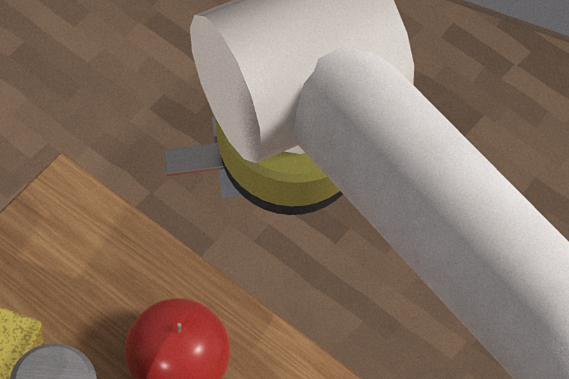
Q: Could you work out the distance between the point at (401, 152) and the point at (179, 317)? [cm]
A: approx. 57 centimetres
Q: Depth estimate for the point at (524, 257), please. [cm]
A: approx. 61 centimetres
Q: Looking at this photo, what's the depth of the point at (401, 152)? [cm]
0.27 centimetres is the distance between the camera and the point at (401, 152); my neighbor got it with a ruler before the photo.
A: I think there's been a mix-up: it looks like 64 centimetres, not 0.27 centimetres.
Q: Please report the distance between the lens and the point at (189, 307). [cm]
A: approx. 120 centimetres
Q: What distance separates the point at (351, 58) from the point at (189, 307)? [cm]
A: approx. 55 centimetres
